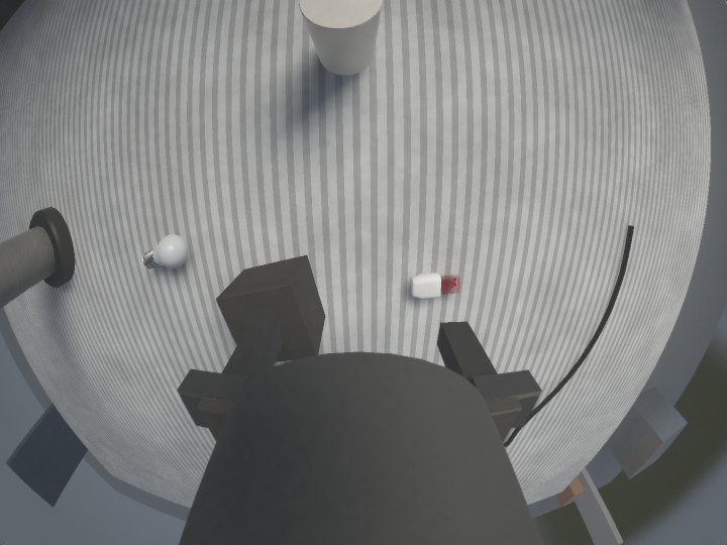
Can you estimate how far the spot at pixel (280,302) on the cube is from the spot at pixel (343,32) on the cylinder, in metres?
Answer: The distance is about 0.139 m.
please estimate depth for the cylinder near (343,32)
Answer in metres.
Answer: Depth: 0.089 m.
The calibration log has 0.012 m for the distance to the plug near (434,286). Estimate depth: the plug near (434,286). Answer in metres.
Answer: I think there's been a mix-up: it looks like 0.192 m, not 0.012 m.
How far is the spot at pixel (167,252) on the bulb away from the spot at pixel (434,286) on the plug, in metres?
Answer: approx 0.191 m
